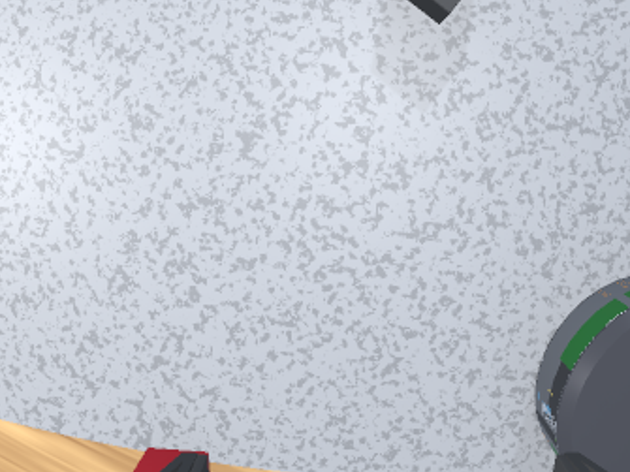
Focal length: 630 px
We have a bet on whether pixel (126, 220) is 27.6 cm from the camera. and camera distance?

22.1 cm

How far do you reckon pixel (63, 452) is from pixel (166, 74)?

16.2 cm

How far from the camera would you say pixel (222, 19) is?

20.8 cm

